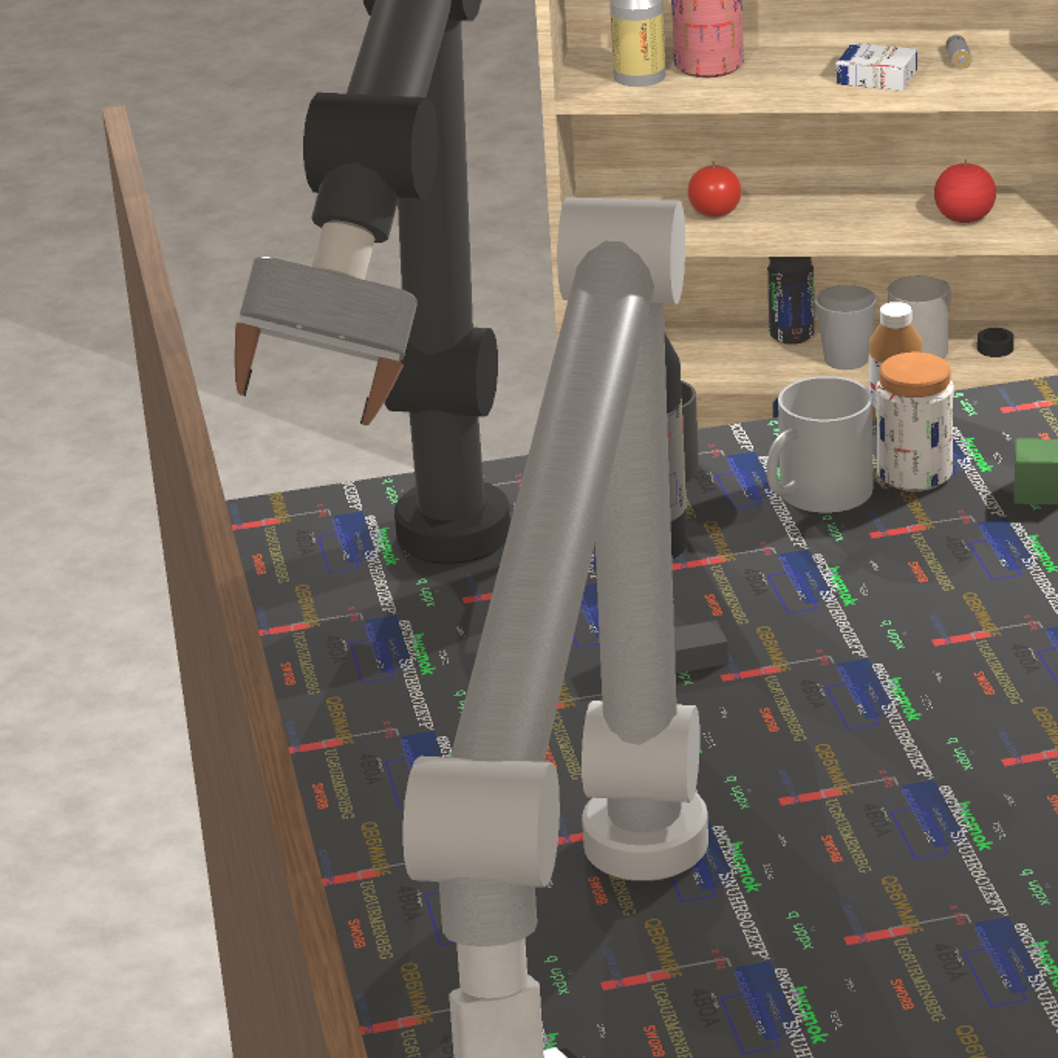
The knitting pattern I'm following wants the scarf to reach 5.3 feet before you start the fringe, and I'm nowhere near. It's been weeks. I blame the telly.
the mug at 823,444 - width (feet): 0.3
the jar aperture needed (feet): 0.2
